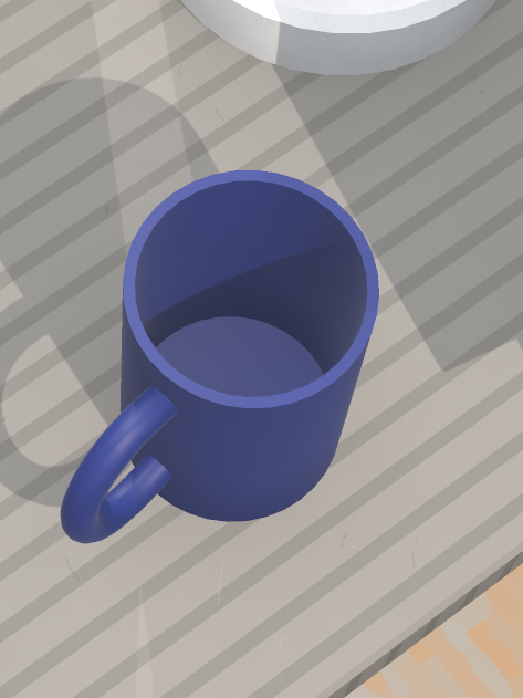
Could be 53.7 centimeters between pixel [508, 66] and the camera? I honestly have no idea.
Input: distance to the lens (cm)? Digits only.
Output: 73.2
